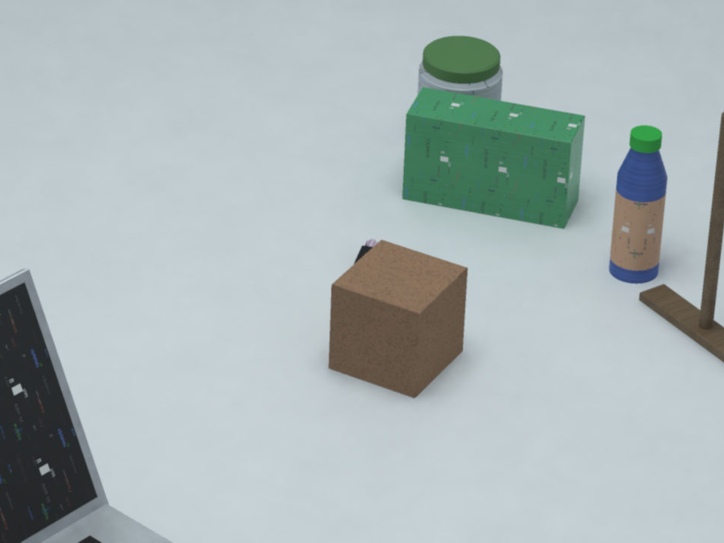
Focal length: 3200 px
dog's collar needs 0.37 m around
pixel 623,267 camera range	3.06 m
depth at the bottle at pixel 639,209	3.02 m
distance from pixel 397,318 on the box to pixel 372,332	0.03 m
